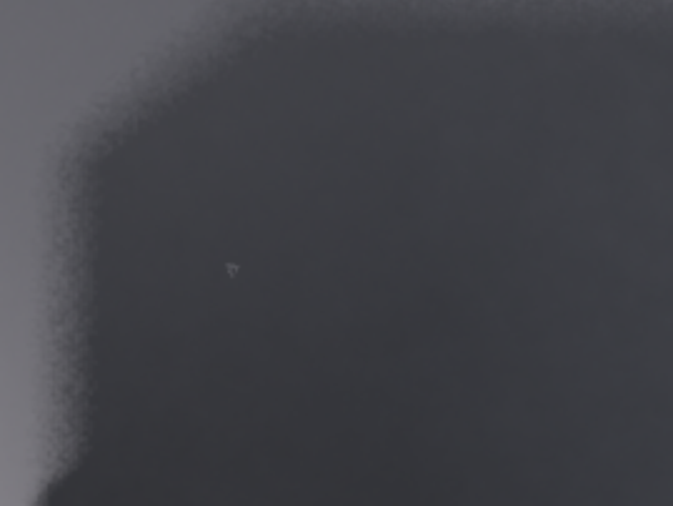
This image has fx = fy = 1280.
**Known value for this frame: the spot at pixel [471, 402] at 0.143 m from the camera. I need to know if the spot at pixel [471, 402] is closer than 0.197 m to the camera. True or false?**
True

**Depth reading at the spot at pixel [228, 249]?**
0.14 m

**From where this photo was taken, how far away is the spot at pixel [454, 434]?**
0.143 m

